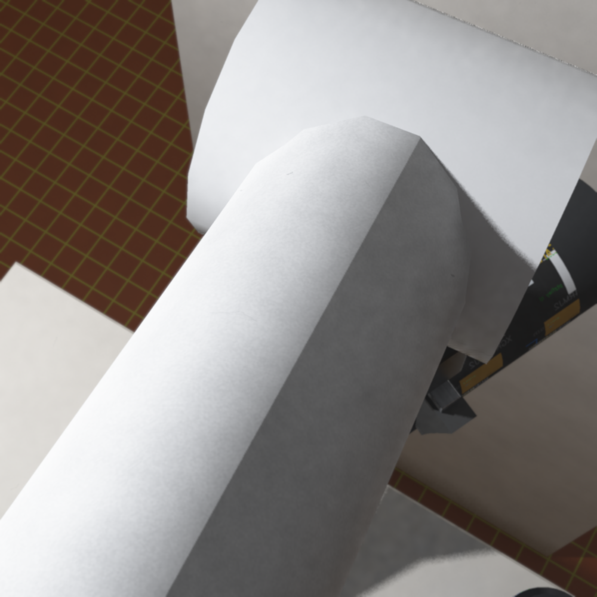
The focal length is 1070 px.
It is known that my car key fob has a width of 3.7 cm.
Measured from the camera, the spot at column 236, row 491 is 21.9 cm away.
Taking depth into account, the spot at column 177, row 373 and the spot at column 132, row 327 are 140.6 cm apart.
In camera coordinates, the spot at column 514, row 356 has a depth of 59.2 cm.
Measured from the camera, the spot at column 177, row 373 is 23.8 cm away.
